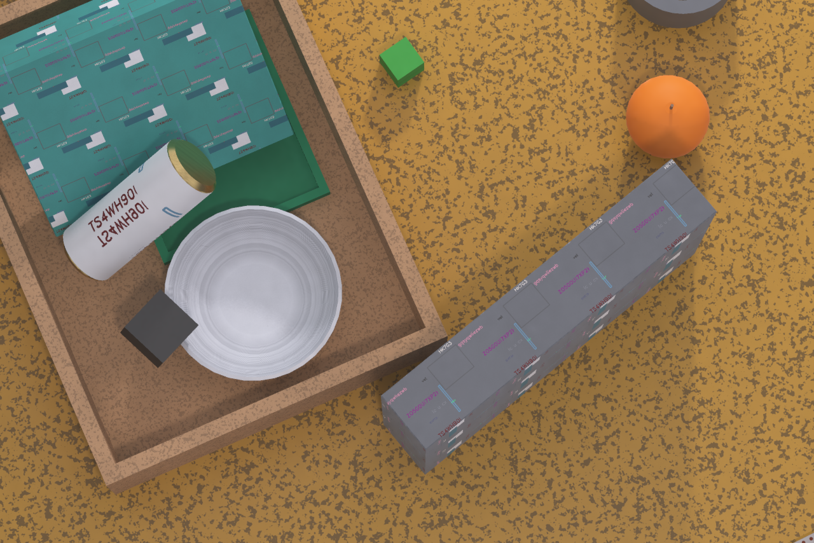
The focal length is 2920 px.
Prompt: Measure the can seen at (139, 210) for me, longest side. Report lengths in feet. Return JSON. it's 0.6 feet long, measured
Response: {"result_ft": 0.6}

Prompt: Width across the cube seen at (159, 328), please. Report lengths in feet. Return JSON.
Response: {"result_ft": 0.2}

